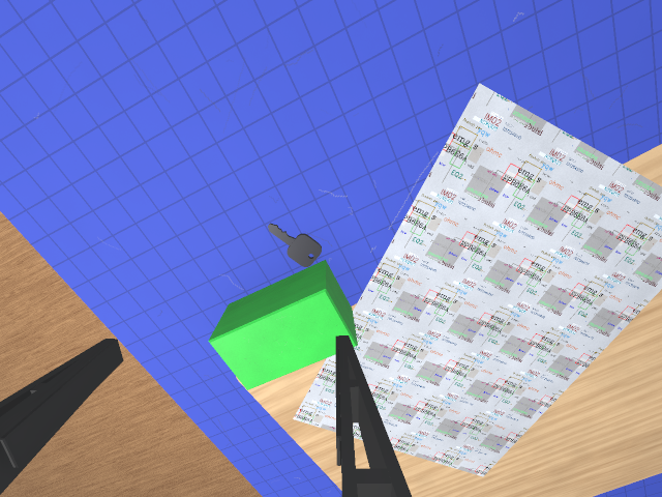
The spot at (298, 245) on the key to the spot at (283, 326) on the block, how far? Approx. 0.056 meters
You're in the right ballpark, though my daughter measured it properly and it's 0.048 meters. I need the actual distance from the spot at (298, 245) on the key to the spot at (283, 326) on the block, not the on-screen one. 0.048 meters
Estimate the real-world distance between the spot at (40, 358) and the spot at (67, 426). Approx. 0.35 meters
